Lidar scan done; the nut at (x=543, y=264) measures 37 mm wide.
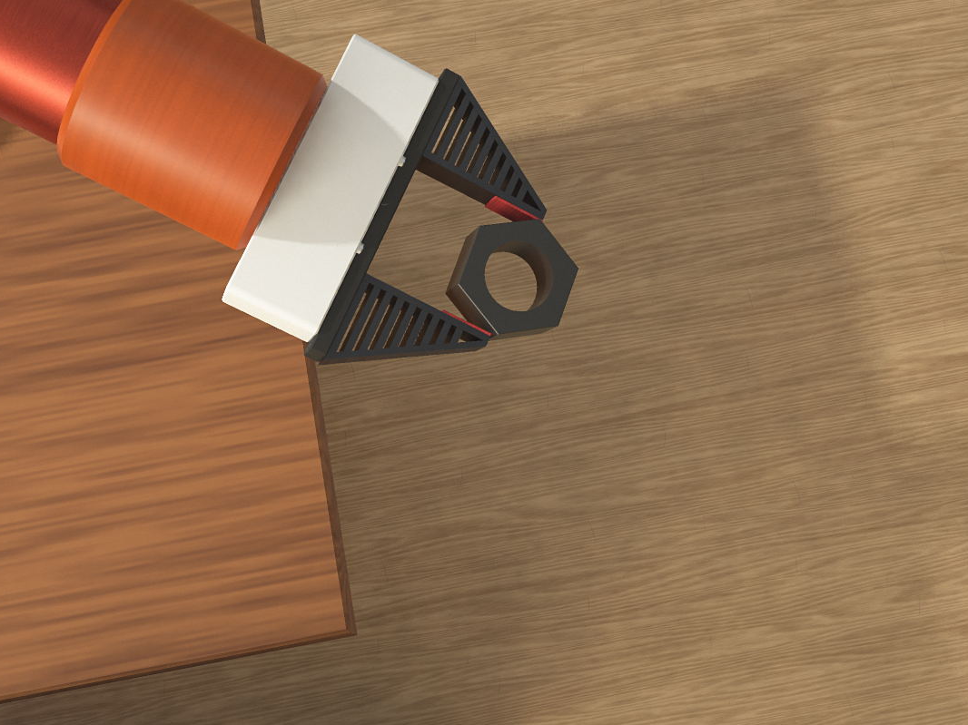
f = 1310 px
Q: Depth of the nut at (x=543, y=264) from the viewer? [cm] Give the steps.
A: Actual span ≈ 3.7 cm, as given
Opposite edges: (465, 317), (559, 244)
Span in the image = √((559 − 465)² + (317 − 244)²) = 119 px
Distance from the camera = focal length × actual span / span in the image = 1310 × 3.7 / 119 = 40.7 cm
